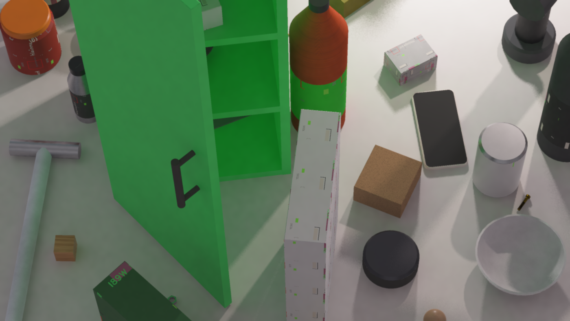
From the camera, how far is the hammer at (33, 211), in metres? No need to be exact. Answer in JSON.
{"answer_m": 2.3}
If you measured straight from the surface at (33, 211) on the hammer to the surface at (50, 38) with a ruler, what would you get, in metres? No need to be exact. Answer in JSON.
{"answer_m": 0.3}
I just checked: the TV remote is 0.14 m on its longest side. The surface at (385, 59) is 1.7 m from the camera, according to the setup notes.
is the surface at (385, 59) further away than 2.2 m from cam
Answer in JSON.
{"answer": false}
